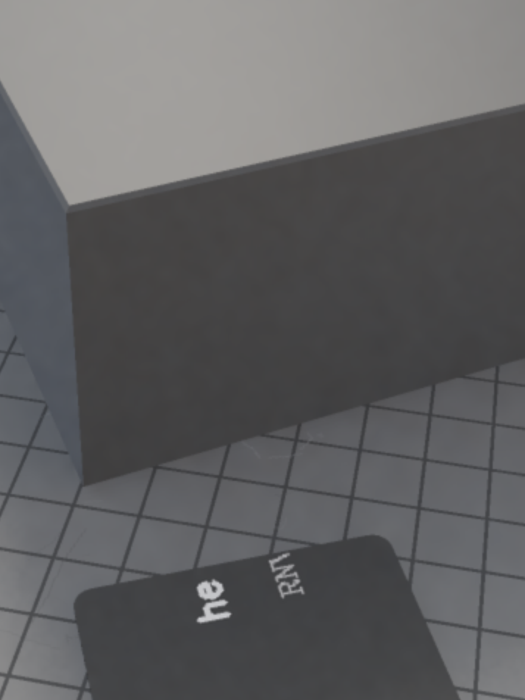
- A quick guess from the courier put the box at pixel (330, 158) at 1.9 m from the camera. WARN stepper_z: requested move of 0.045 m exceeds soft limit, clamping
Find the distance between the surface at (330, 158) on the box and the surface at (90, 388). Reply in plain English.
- The straight-line distance between the surface at (330, 158) on the box and the surface at (90, 388) is 0.06 m.
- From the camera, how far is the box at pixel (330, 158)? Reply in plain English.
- The camera is separated from the box at pixel (330, 158) by 0.23 m.
